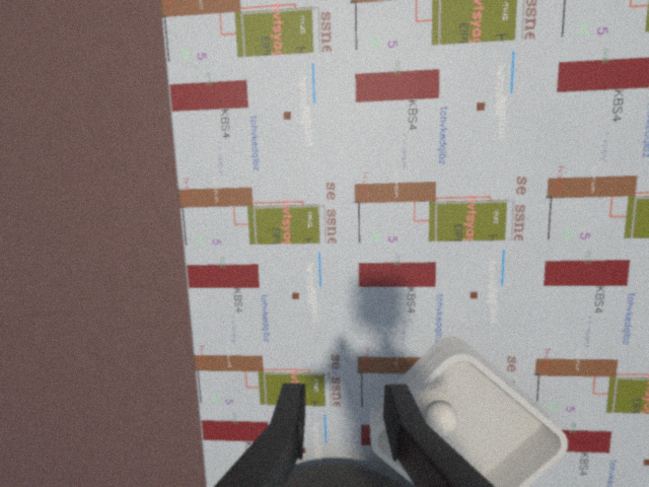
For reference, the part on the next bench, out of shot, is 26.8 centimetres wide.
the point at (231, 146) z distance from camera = 35.8 centimetres
